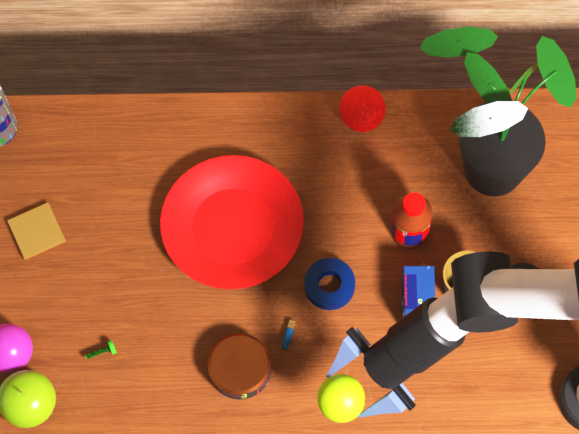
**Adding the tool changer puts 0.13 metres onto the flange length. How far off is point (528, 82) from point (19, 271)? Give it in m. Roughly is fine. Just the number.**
1

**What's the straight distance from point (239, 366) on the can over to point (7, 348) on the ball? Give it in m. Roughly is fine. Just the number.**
0.3

